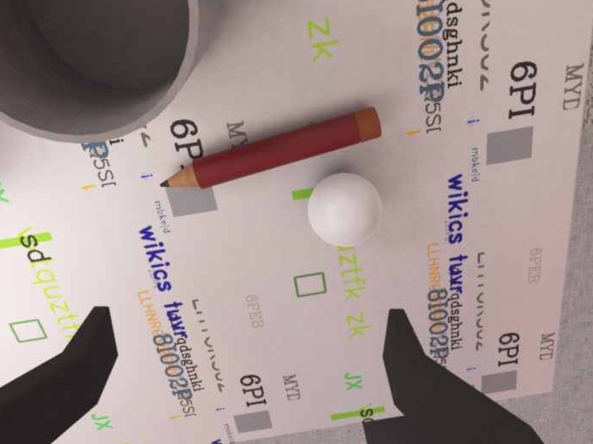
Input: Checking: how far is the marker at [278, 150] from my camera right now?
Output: Approx. 25.8 cm.
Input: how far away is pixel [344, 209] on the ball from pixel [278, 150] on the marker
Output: Approx. 4.6 cm.
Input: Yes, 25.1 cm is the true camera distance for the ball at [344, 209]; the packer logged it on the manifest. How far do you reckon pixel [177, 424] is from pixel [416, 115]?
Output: Approx. 27.1 cm.
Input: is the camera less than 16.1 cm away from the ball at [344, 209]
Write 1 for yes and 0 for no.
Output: 0
